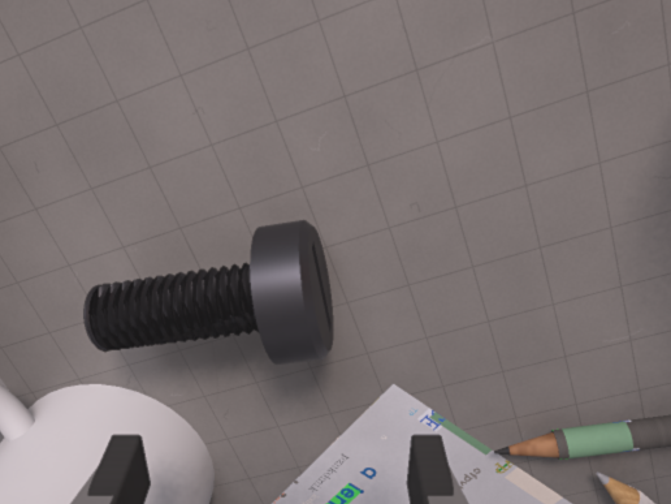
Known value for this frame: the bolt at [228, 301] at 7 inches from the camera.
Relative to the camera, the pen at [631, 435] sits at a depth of 9 inches.
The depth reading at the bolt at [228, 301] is 7 inches.
